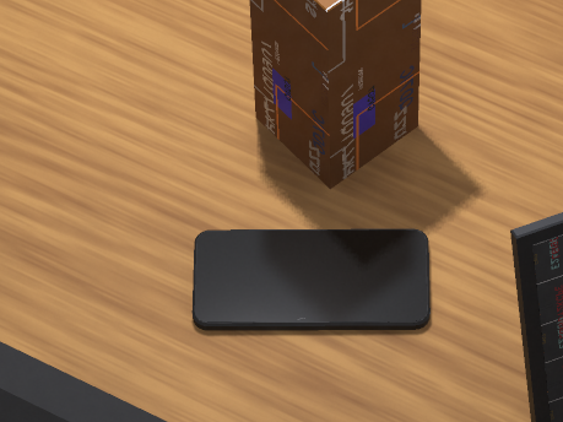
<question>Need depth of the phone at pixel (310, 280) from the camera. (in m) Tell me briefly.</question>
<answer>Around 1.84 metres.</answer>
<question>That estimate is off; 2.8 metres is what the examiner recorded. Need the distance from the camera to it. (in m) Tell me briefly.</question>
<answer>It's 2.8 metres, as stated.</answer>
